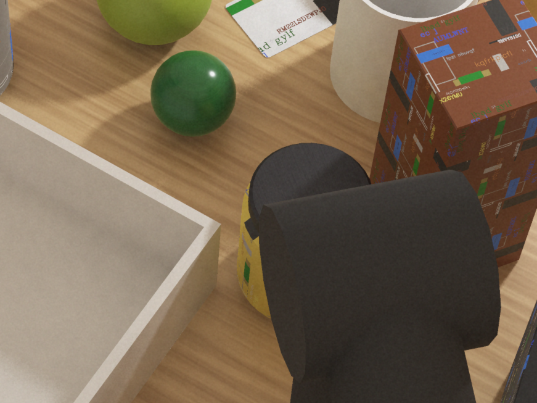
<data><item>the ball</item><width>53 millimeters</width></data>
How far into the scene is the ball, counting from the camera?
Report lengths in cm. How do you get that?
Real size = 5.3 cm (given)
Edge pixels: (163, 123), (223, 63)
Size in pixels = sqrt((223 - 163)**2 + (123 - 63)**2) = 85 px
Focal length ~ 1860 px
Distance = focal length * real size / size in pixels = 1860 * 5.3 / 85 = 116.0 cm
